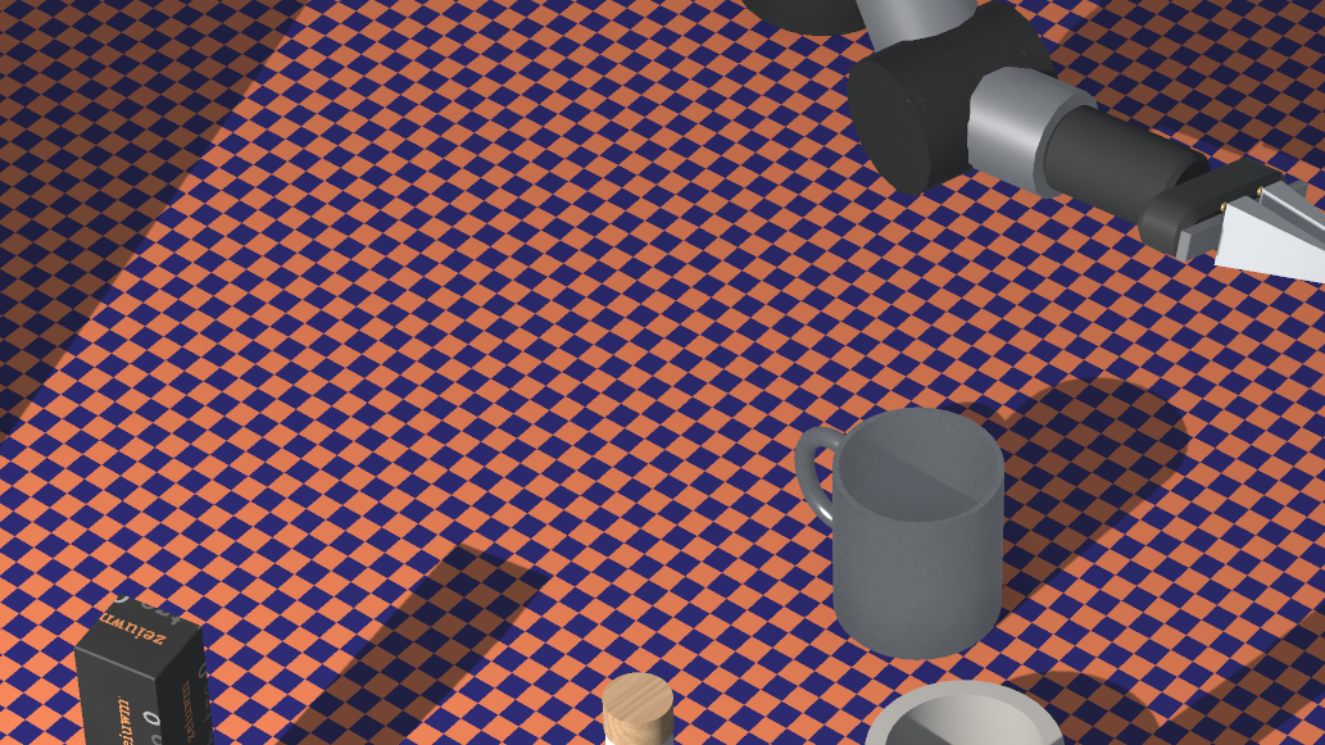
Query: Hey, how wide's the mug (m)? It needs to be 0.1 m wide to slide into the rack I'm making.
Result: 0.09 m
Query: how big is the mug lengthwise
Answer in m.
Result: 0.12 m
